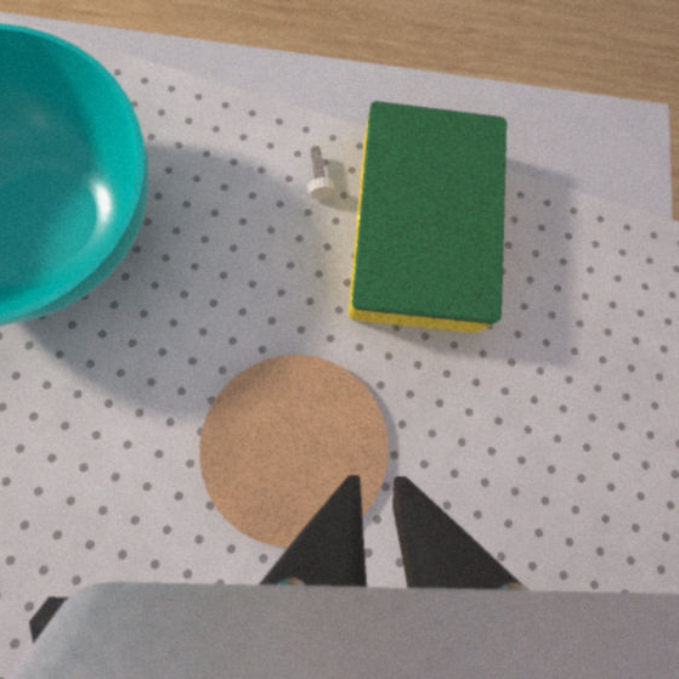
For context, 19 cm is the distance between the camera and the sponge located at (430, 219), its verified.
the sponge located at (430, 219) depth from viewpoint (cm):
19
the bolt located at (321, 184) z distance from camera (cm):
20
